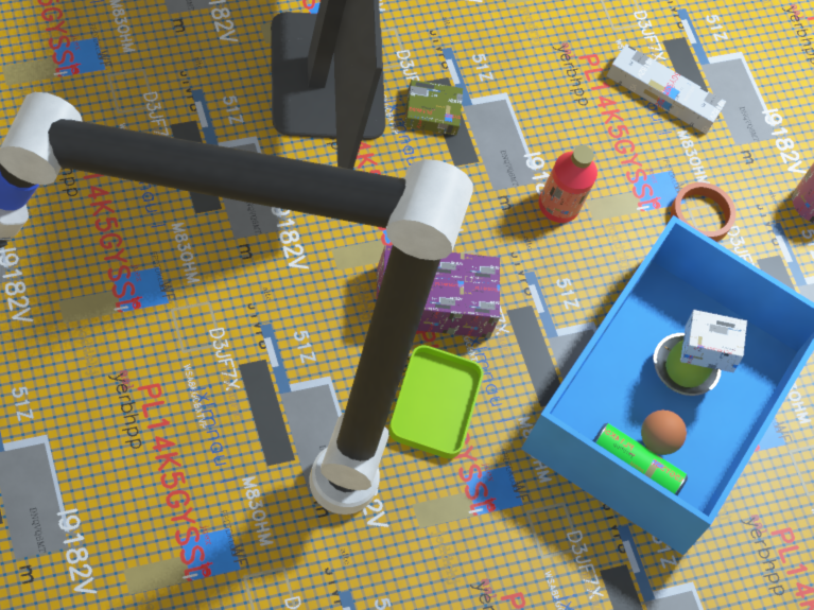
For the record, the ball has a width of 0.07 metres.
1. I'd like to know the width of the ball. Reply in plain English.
0.07 metres, going by the figure you gave.
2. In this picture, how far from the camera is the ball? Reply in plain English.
The depth is 3.03 metres.
